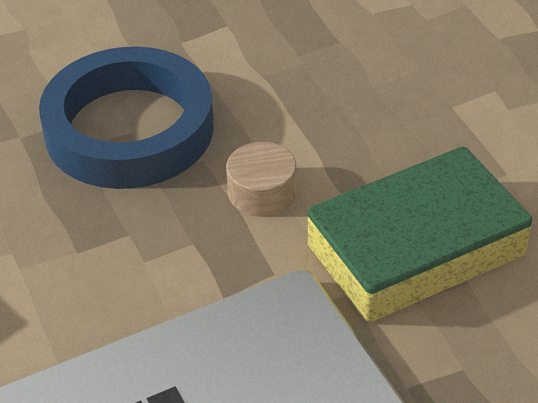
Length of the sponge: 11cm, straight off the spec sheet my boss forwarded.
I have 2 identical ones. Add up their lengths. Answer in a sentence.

That comes to 22cm.

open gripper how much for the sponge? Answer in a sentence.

Measured across, the sponge comes to 7.3cm.

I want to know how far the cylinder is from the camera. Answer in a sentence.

The depth of the cylinder is 74cm.

